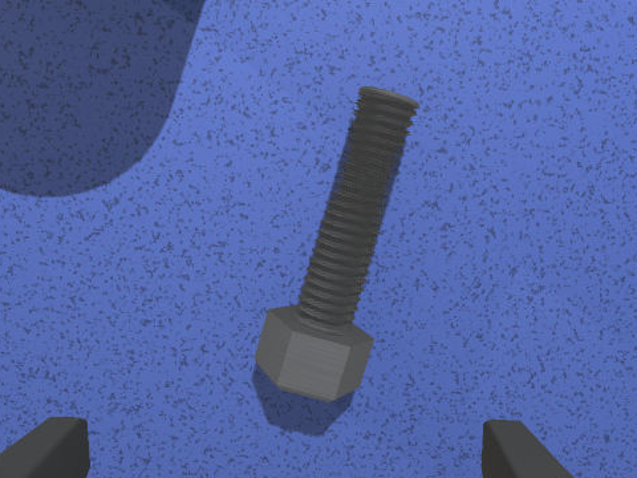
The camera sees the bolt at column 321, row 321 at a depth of 0.176 m.
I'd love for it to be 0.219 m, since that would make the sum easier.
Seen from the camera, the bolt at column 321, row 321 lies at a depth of 0.176 m.
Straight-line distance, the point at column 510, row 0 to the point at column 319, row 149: 0.079 m.
